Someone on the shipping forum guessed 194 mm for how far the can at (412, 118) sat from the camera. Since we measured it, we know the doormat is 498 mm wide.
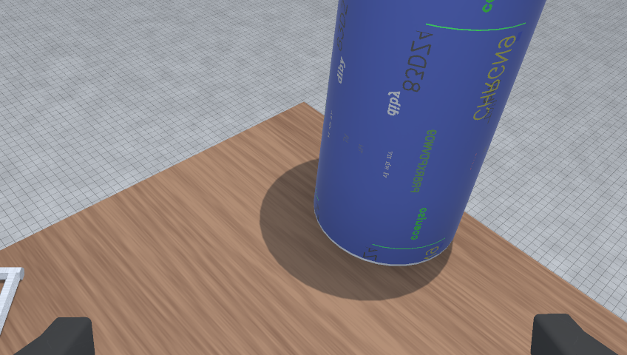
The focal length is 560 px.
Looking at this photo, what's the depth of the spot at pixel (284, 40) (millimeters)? 2140 mm
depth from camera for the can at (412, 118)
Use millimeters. 147 mm
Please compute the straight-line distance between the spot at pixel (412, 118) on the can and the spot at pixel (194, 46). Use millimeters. 2011 mm
